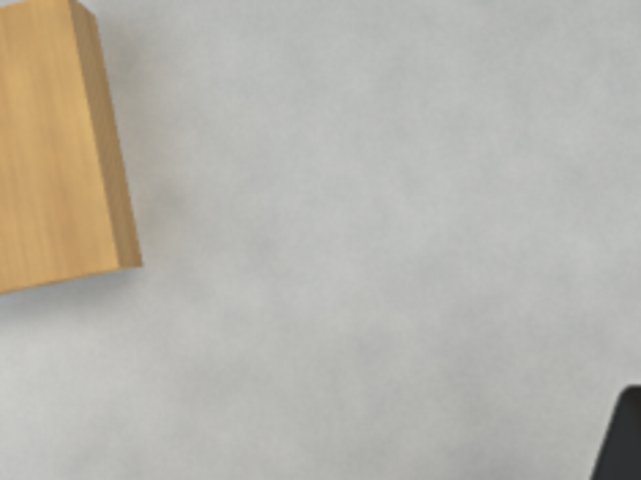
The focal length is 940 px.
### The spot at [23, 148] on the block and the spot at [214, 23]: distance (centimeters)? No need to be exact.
4

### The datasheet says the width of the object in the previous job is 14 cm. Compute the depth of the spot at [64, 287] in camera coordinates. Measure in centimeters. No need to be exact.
16

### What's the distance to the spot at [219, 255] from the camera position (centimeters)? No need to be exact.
16

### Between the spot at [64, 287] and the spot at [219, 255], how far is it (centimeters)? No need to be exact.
3

